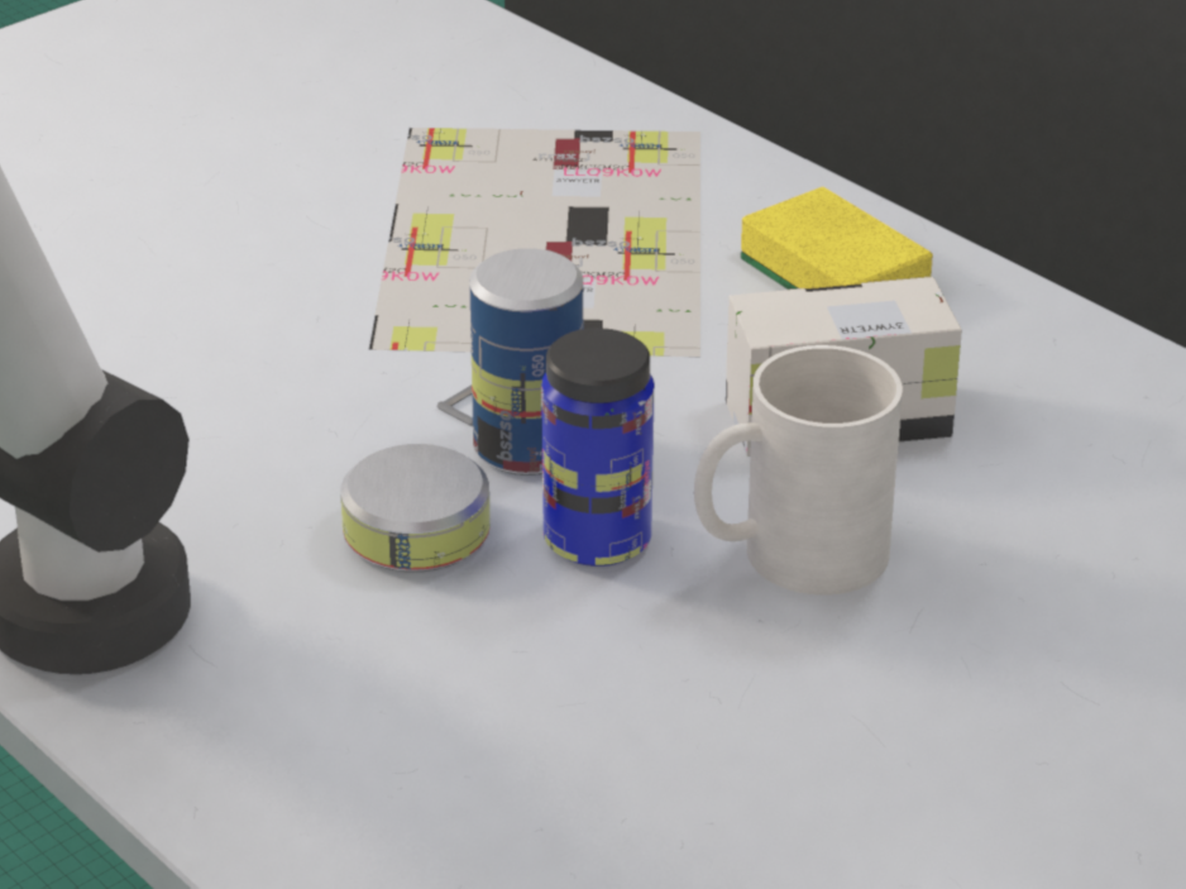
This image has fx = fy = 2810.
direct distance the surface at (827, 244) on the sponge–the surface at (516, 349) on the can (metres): 0.3
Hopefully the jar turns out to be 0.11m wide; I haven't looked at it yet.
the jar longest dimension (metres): 0.13
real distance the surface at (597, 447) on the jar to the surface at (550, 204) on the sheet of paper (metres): 0.43
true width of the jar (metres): 0.06
